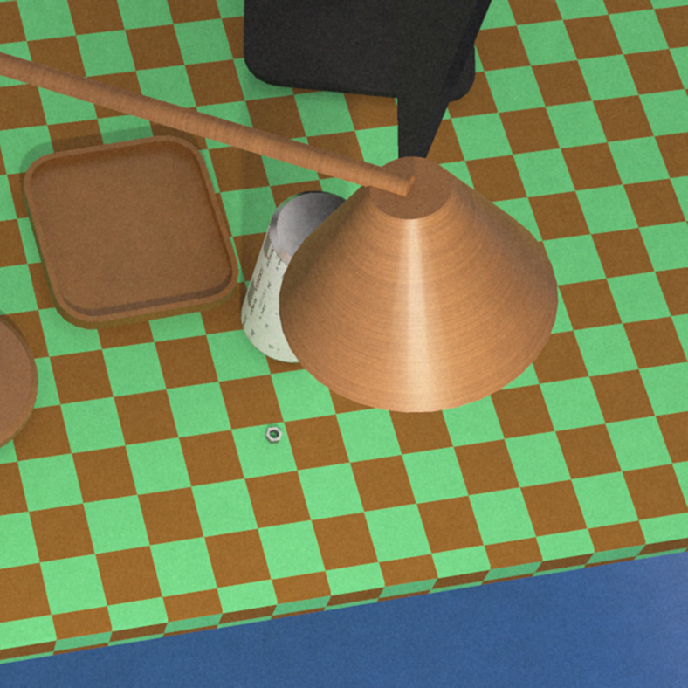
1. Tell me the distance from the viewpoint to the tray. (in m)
1.7 meters
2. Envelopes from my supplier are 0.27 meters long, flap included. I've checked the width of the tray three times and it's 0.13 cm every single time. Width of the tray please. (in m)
I think there's been a mix-up: it looks like 0.13 meters, not 0.13 cm.
